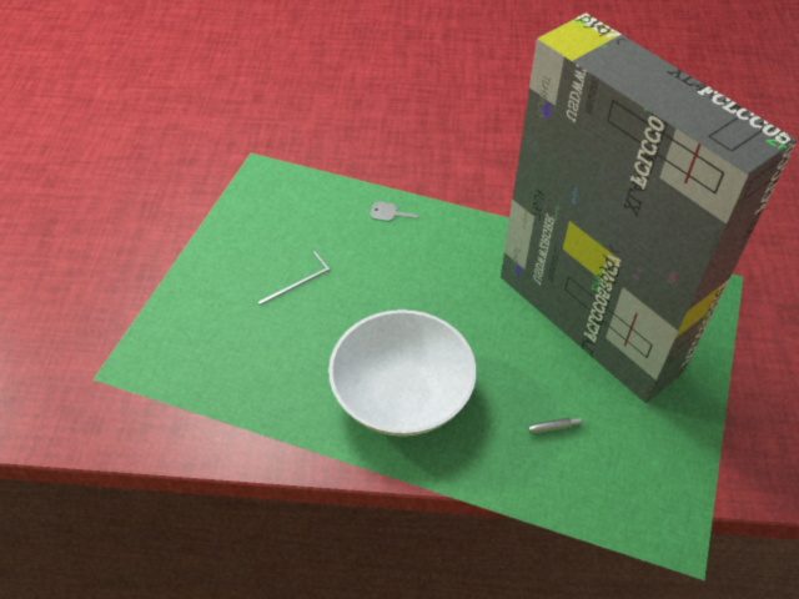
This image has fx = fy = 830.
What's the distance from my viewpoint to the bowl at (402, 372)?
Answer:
approx. 78.3cm
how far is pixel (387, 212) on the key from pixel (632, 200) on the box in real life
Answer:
approx. 33.4cm
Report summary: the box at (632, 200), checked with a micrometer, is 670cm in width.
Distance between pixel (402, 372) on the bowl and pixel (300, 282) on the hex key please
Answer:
approx. 15.2cm
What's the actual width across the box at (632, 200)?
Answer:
About 20cm, going by the photo. Is 670cm a typo?
